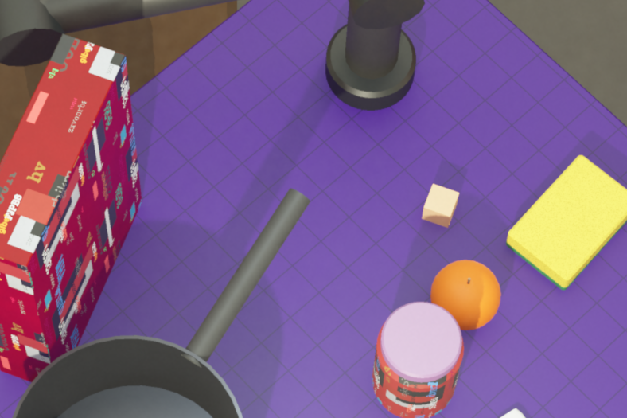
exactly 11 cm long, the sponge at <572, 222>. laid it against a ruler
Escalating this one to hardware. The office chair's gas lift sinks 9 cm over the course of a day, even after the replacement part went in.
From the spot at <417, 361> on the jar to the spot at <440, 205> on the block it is 20 cm.
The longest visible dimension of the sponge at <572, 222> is 11 cm.
